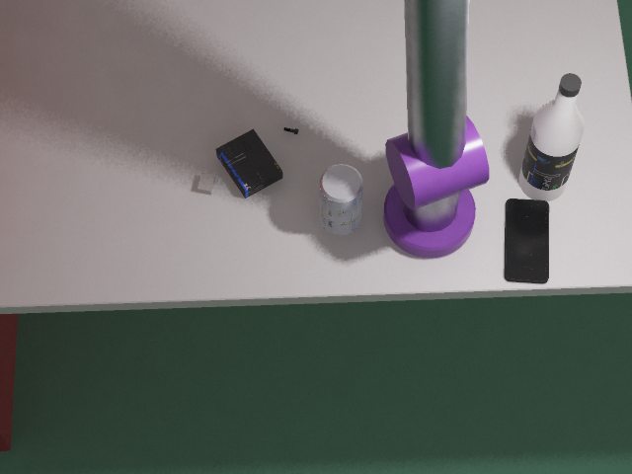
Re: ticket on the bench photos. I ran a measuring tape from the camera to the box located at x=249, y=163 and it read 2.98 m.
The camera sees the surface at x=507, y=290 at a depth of 2.9 m.
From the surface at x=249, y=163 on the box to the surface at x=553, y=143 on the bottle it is 0.61 m.
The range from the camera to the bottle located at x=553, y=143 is 2.77 m.
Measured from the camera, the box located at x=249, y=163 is 2.98 m away.
